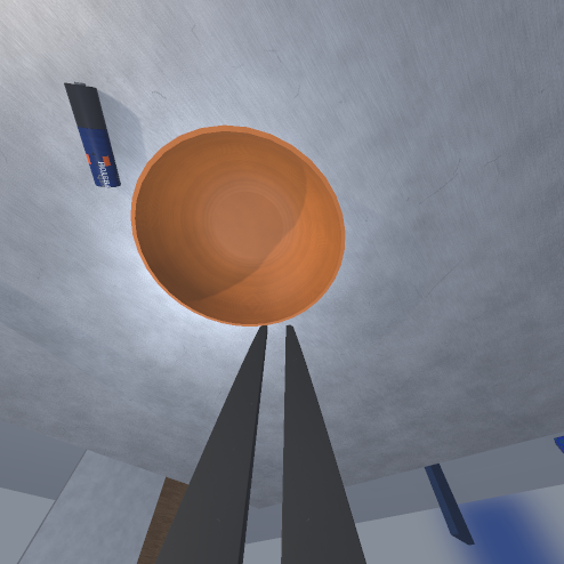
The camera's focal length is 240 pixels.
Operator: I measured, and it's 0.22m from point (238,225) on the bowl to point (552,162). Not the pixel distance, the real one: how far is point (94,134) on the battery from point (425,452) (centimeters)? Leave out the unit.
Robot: 58.9
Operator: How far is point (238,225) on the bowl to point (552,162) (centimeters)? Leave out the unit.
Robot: 22
